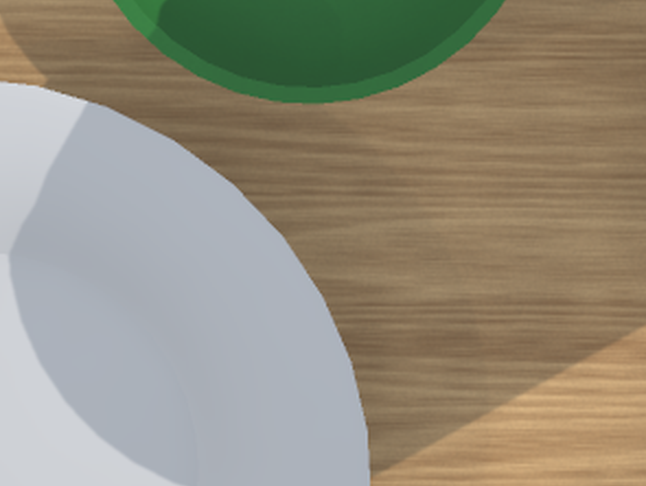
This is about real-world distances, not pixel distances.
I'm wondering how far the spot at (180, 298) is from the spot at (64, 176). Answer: 3.2 centimetres
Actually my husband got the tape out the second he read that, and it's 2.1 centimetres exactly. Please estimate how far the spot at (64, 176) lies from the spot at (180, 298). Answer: 2.1 centimetres
